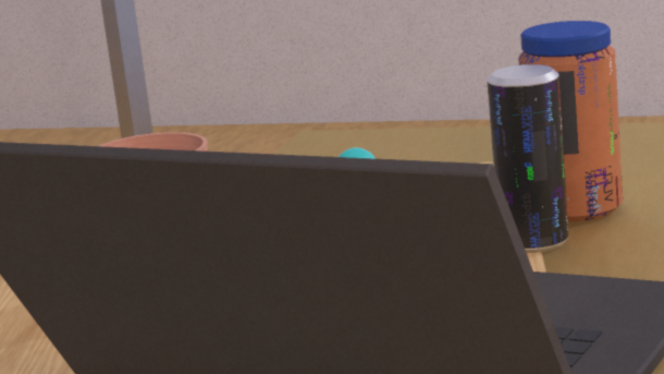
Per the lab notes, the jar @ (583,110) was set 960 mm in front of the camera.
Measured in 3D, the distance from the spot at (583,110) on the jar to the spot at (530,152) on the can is 67 mm.
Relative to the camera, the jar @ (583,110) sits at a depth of 960 mm.
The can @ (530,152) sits 914 mm from the camera.
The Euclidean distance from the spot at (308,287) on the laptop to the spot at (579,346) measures 176 mm.
